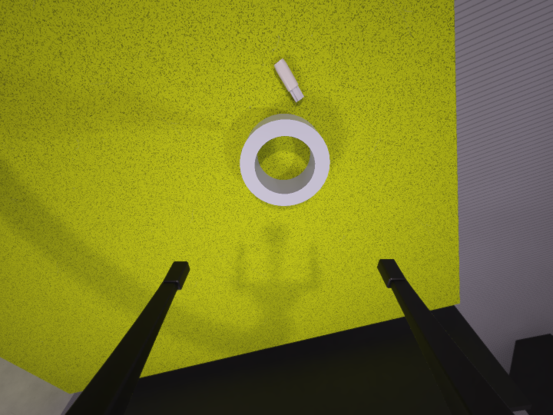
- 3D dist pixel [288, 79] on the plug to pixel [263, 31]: 5.8 centimeters.
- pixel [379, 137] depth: 31.3 centimeters.
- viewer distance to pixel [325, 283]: 45.6 centimeters.
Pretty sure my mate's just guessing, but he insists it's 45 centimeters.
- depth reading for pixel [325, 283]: 45.6 centimeters.
